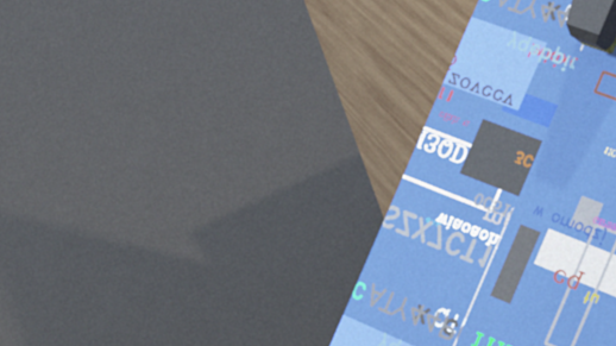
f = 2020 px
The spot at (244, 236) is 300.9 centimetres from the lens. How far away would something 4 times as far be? Going by the figure you gave, it's 1203.6 centimetres.
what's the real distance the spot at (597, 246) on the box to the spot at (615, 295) It comes to 1.1 centimetres.
